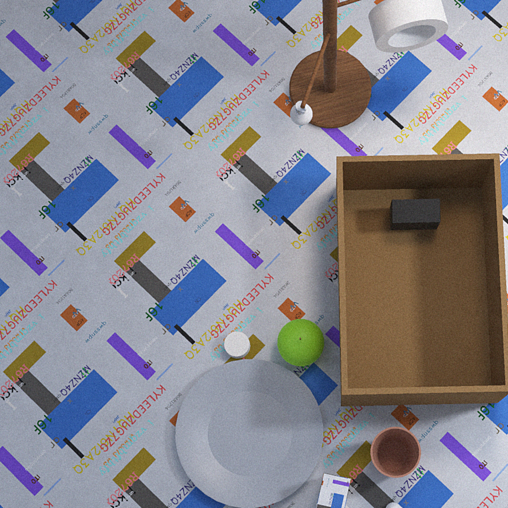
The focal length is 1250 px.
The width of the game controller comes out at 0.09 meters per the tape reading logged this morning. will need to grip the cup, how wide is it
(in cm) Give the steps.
Distance ≈ 199.6 cm
Edges: (370, 452), (420, 452)
Size in pixels = 420 - 370 = 50 px
Real size = distance × size in pixels / focal length = 199.6 × 50 / 1250 = 8.0 cm
